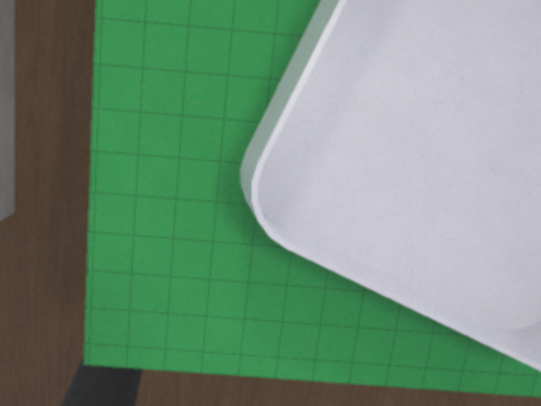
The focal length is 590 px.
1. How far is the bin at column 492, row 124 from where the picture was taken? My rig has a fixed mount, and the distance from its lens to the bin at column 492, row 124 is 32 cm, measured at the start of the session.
32 cm
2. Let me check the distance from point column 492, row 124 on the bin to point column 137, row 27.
Approximately 18.5 cm
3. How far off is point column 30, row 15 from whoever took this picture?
Approximately 71.9 cm
